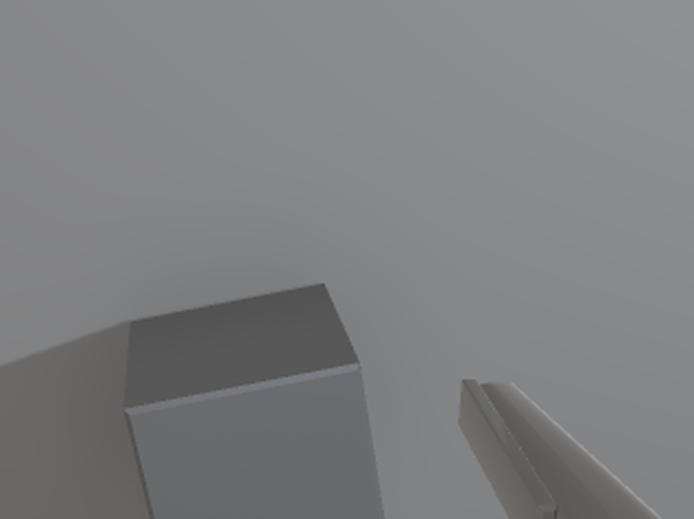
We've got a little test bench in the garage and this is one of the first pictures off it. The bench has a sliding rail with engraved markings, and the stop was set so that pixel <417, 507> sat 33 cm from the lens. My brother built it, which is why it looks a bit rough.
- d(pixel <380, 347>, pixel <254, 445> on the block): 7.4 cm
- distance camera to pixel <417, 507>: 33 cm
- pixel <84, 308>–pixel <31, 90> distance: 6.6 cm
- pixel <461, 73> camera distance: 28.6 cm
